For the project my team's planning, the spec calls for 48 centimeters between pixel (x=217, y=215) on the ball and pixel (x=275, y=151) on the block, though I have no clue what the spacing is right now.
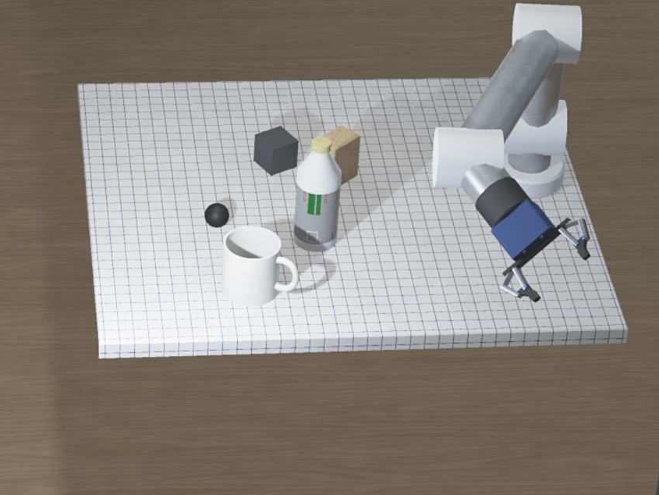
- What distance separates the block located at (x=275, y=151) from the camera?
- The z-distance from the camera to the block located at (x=275, y=151) is 441 centimeters.
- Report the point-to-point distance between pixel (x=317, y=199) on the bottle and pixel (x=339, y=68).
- The straight-line distance between pixel (x=317, y=199) on the bottle and pixel (x=339, y=68) is 209 centimeters.
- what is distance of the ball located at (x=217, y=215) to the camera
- The distance between the lens and the ball located at (x=217, y=215) is 428 centimeters.
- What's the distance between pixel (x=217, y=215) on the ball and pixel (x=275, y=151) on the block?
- The 3D distance between pixel (x=217, y=215) on the ball and pixel (x=275, y=151) on the block comes to 19 centimeters.
